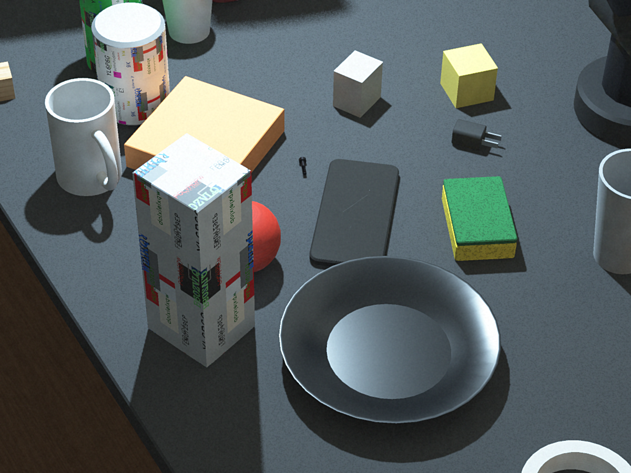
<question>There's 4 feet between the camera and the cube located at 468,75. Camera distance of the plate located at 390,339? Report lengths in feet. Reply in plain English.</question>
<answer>3.5 feet from the camera.</answer>
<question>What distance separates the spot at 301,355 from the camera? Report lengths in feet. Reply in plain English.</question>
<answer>That's 3.4 feet.</answer>
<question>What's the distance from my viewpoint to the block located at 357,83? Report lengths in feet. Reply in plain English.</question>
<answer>Depth: 4 feet.</answer>
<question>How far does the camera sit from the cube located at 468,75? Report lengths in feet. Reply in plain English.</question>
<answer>That's 4 feet.</answer>
